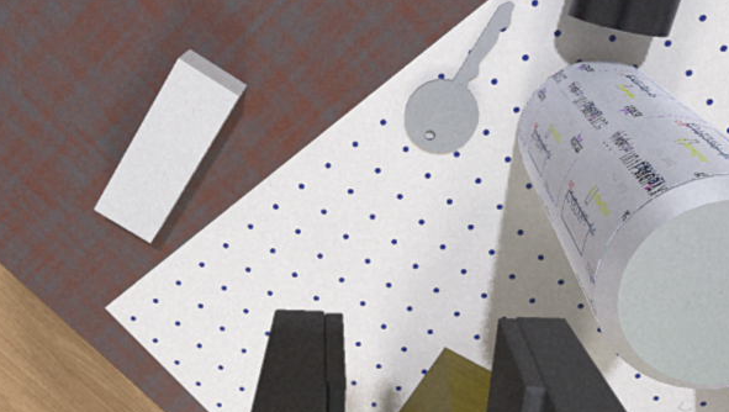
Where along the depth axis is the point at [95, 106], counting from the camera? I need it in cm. 31.5
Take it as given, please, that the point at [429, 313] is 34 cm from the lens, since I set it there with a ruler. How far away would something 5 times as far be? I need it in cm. 170
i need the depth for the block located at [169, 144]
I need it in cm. 30
